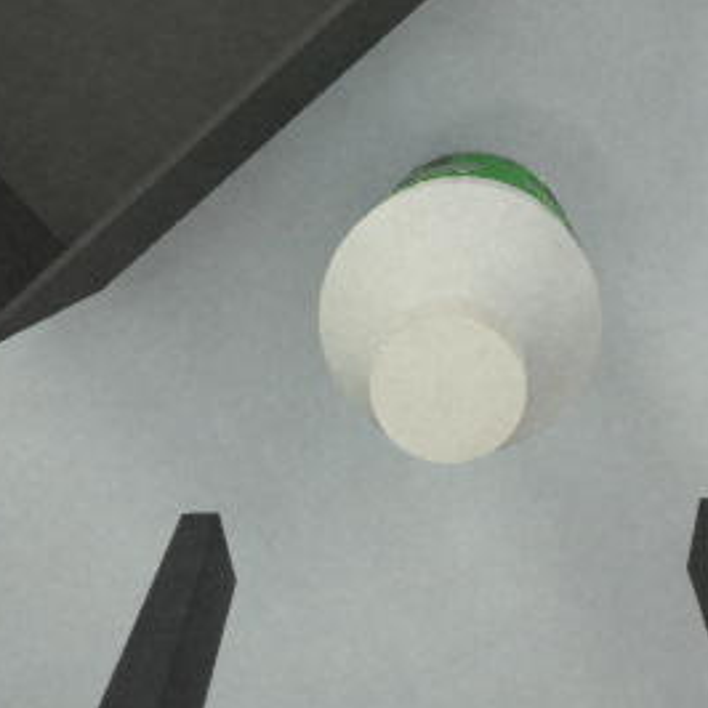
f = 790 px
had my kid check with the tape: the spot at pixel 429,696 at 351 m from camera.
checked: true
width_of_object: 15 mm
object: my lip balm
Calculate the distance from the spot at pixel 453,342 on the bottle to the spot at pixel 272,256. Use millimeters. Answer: roughly 162 mm
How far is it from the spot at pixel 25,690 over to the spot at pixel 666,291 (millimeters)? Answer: roughly 324 mm
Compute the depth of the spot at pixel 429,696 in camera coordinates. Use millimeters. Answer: 351 m can't be right. It looks like about 351 mm.
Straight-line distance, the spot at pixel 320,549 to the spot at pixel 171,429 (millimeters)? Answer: roughly 77 mm
